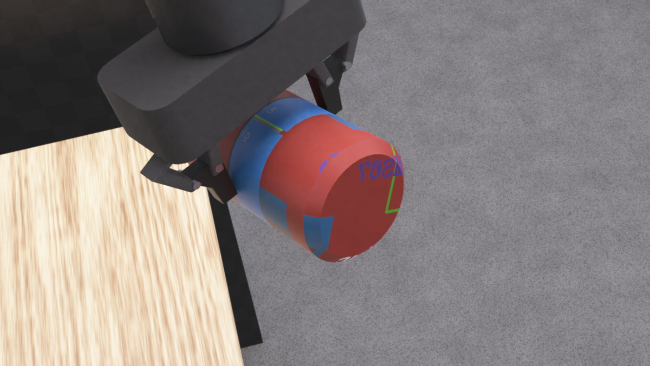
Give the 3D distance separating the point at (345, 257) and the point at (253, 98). approx. 3.8in
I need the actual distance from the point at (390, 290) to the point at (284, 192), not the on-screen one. approx. 45.4in
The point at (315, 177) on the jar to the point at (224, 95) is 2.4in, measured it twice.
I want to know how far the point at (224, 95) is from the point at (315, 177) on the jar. 2.4in
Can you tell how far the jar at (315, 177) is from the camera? approx. 18.9in
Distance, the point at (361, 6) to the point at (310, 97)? approx. 57.6in
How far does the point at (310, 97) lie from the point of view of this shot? approx. 77.2in
